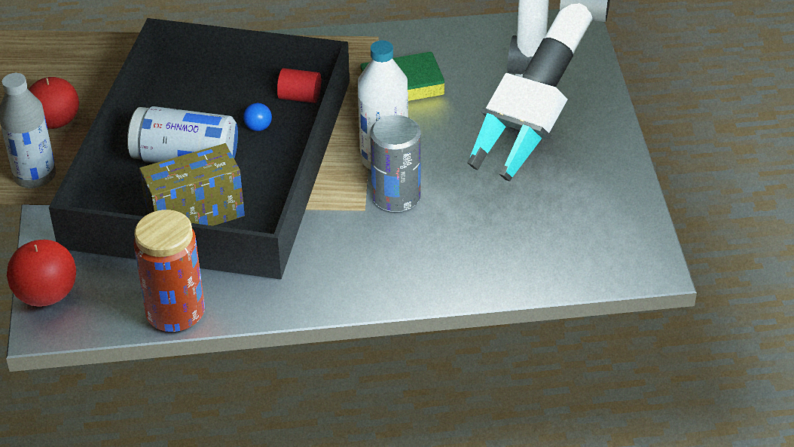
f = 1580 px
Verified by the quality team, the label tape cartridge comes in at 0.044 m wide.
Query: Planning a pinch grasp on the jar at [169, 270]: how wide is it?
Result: The jar at [169, 270] has a width of 0.07 m.
